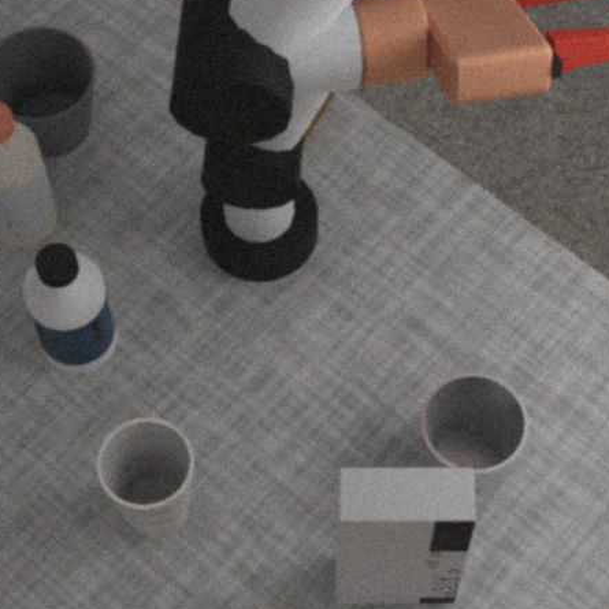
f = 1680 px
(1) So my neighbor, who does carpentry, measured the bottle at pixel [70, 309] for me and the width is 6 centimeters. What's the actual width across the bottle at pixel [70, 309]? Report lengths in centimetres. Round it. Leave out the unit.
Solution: 6
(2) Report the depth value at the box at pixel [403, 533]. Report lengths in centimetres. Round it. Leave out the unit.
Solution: 118
